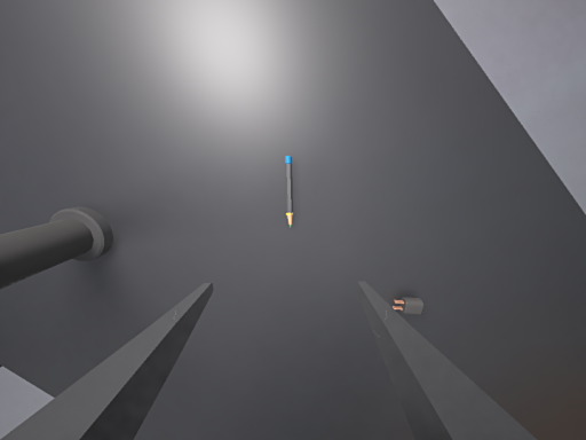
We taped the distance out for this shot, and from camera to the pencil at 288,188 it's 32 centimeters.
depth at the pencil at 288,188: 32 centimeters
